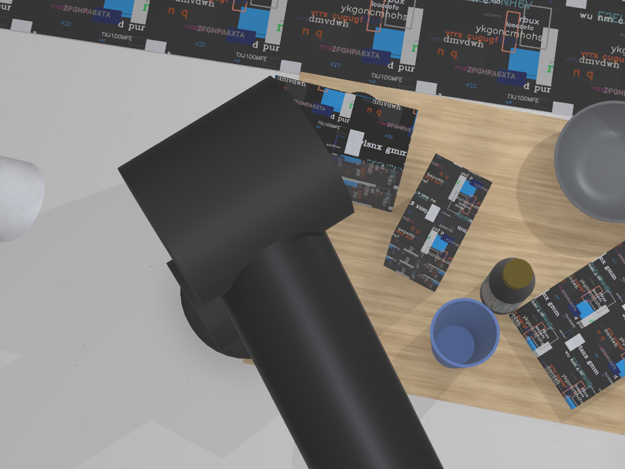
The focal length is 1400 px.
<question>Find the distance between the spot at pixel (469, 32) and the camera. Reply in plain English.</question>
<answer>About 246 centimeters.</answer>
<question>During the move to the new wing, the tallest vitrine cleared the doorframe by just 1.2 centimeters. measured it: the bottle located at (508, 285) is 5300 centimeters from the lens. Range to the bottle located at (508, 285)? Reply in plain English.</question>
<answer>That 5300 centimeters doesn't fit this picture. I'd estimate 141 centimeters.</answer>
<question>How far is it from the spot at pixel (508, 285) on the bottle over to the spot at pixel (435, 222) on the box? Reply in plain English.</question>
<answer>Estimated: 10 centimeters.</answer>
